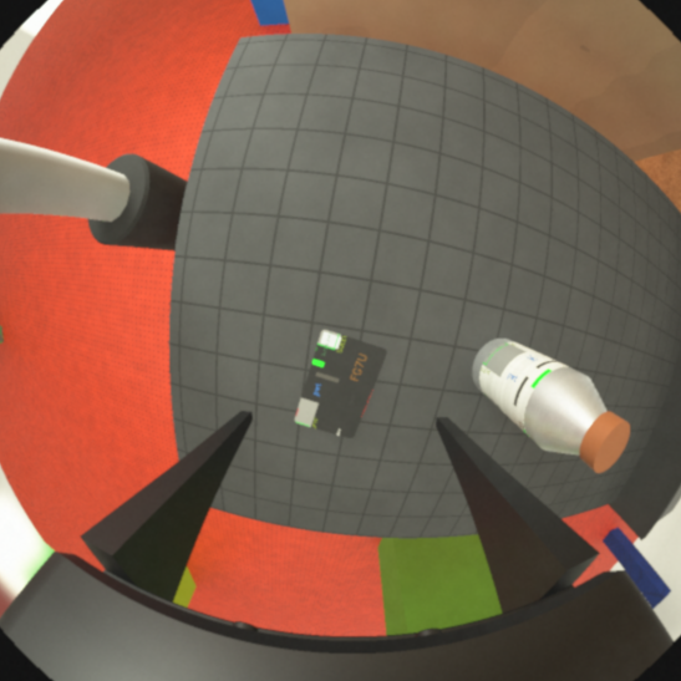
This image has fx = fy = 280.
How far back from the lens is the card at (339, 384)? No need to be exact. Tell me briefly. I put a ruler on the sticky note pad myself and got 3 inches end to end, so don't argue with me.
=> Around 9 inches.
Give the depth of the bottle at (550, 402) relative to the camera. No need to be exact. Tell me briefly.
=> About 5 inches.
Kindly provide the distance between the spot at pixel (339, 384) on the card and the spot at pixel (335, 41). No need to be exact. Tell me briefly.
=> Looks like 13 inches.
